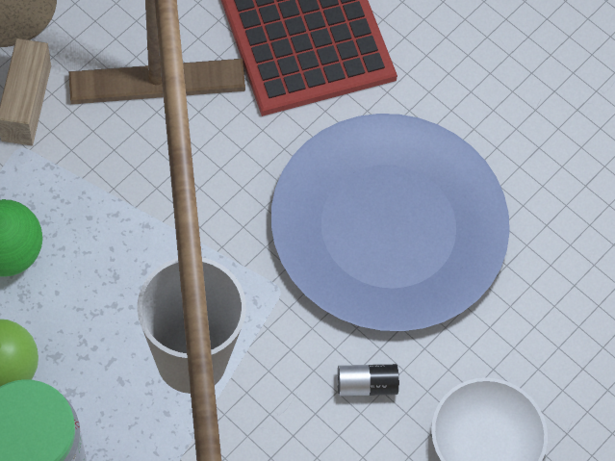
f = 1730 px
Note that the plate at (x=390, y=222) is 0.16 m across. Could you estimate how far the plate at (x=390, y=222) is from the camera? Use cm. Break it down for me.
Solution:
Real size = 16.0 cm, as given
Edges: (271, 222), (508, 222)
Size in pixels = 508 - 271 = 237 px
Depth = focal length * real size / size in pixels = 1730 * 16.0 / 237 = 116.8 cm
